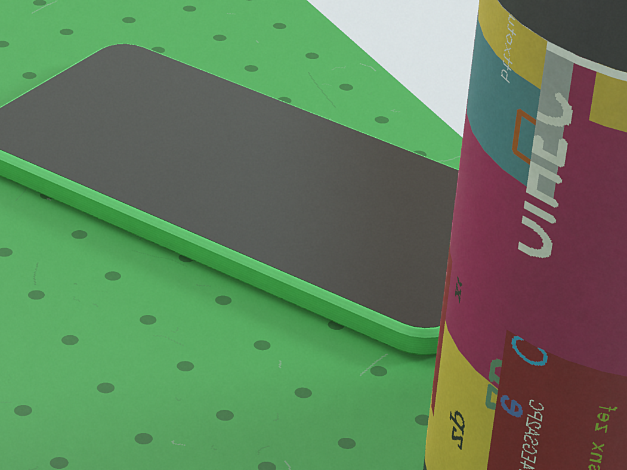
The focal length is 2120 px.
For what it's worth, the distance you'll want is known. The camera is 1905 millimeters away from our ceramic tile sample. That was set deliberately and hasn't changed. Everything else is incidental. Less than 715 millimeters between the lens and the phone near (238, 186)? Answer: Yes.
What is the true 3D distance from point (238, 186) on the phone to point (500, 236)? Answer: Around 205 millimeters.
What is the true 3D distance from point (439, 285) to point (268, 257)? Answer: Around 45 millimeters.
